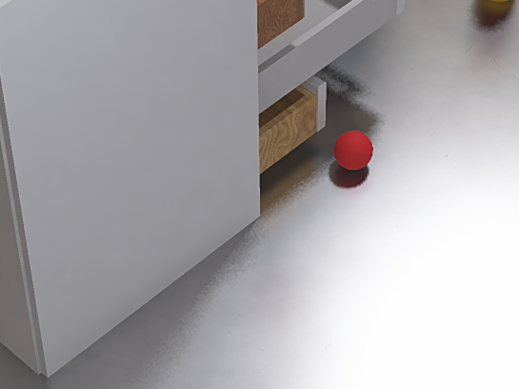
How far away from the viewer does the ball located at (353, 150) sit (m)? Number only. 1.68
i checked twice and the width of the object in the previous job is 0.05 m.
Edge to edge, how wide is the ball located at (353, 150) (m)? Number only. 0.04
